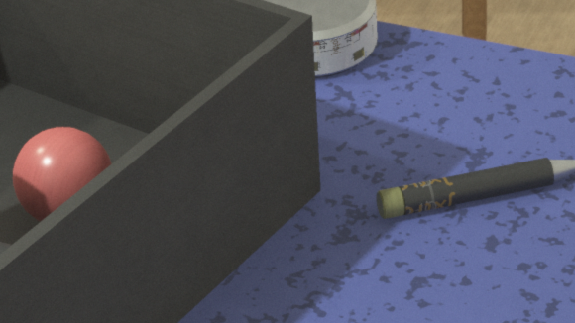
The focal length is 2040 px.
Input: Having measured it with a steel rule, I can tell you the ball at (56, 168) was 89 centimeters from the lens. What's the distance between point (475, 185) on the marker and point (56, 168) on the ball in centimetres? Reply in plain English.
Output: Taking depth into account, point (475, 185) on the marker and point (56, 168) on the ball are 18.7 cm apart.
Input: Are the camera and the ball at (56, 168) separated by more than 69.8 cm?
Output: Yes
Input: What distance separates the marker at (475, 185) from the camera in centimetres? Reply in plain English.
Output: Seen from the camera, the marker at (475, 185) lies at a depth of 91.5 cm.
